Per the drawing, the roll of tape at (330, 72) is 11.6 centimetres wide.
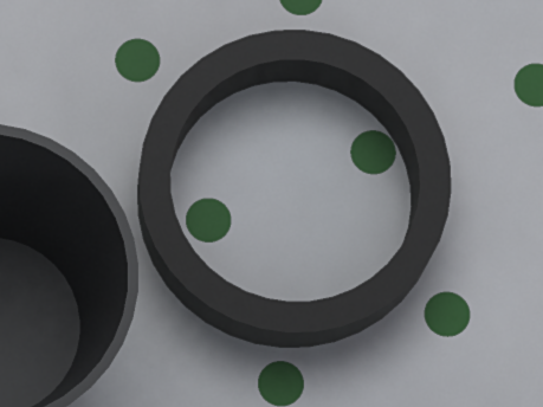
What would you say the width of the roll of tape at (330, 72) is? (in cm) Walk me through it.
Physical size ≈ 11.6 cm, as given
There's nothing to calculate: the width is 11.6 cm.
